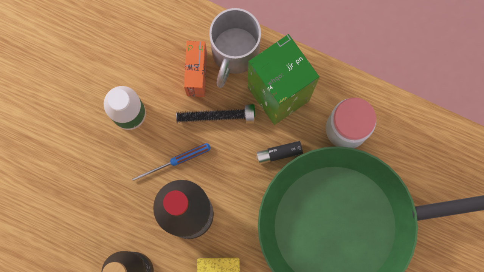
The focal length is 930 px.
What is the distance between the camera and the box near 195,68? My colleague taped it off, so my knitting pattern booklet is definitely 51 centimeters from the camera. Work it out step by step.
Physical size ≈ 3.1 cm
Endpoints: (185, 68), (205, 69)
Size in the image = √((205 − 185)² + (69 − 68)²) = 20 px
Distance from the camera = focal length × physical size / size in the image = 930 × 3.1 / 20 = 144.2 cm
